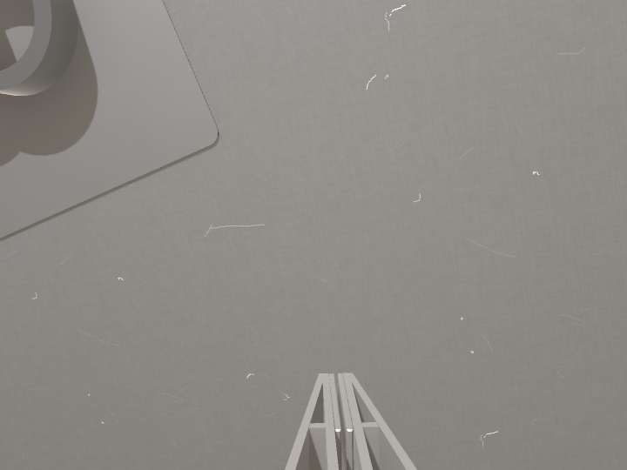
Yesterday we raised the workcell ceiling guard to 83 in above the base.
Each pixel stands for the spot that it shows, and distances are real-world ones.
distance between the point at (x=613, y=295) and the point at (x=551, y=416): 4 in
